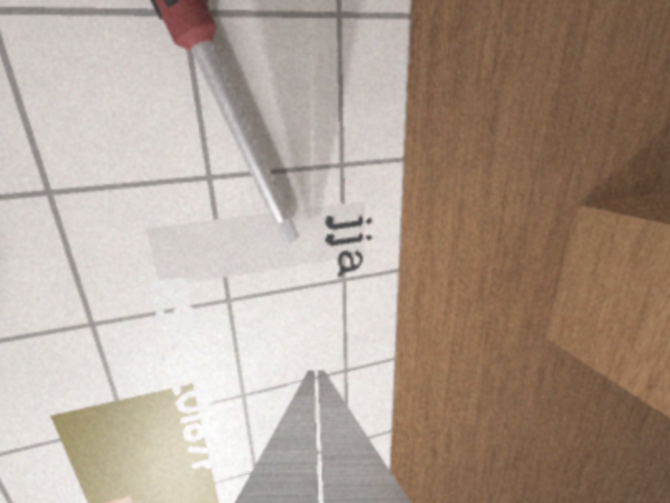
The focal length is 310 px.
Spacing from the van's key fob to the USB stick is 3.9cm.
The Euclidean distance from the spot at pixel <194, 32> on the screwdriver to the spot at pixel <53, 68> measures 5cm.
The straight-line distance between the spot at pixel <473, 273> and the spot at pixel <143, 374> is 132cm.
